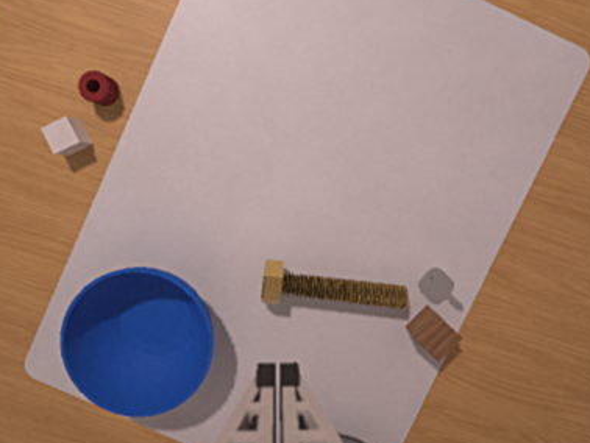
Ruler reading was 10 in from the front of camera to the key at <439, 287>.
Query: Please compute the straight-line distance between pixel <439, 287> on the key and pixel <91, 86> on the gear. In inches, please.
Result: A string stretched from pixel <439, 287> on the key to pixel <91, 86> on the gear would measure 9.8 in.
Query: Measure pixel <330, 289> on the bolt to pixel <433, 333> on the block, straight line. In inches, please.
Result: The vector from pixel <330, 289> on the bolt to pixel <433, 333> on the block has a length of 2.6 in.
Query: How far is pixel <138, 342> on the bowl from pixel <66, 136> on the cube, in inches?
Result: In the real scene, pixel <138, 342> on the bowl and pixel <66, 136> on the cube are separated by 5.3 in, point to point.
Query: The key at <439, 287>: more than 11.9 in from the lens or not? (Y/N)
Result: N
